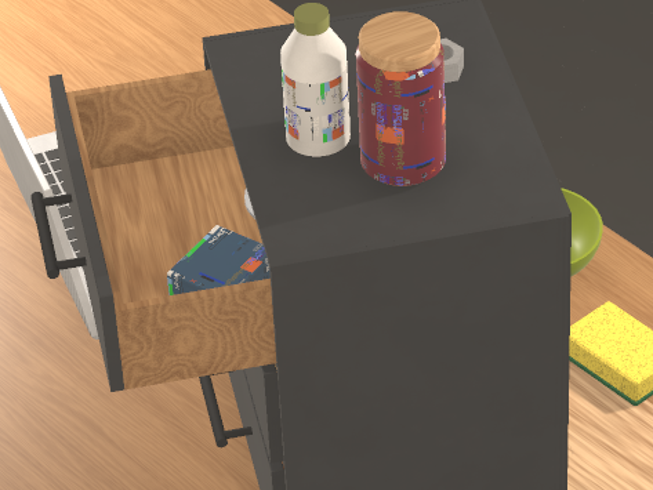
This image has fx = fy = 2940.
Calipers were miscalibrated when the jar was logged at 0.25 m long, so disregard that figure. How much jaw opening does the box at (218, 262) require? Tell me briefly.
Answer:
I'd put it at 0.08 m.
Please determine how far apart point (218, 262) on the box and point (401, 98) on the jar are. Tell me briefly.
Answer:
About 0.25 m.
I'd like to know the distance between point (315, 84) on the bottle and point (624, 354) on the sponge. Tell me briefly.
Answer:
Straight line: 0.51 m.
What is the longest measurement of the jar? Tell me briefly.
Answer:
close to 0.15 m
